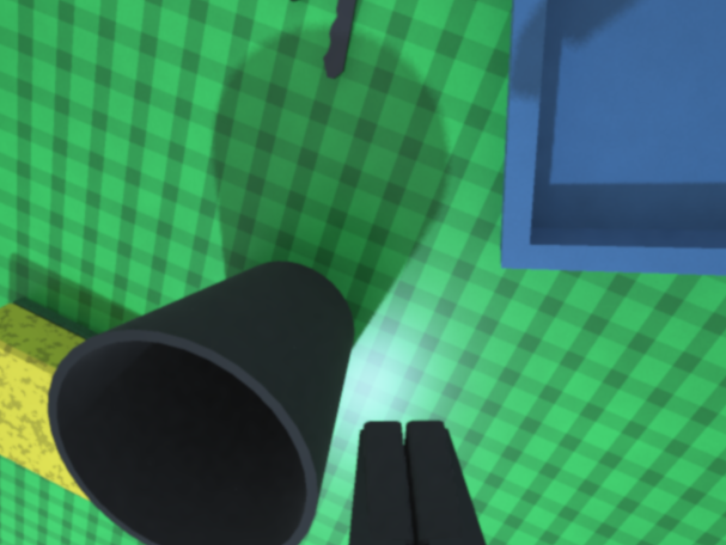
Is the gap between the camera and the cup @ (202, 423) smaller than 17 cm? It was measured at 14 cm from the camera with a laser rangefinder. yes
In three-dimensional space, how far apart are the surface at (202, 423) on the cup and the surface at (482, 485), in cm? roughly 10 cm
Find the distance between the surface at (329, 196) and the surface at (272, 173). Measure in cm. roughly 2 cm
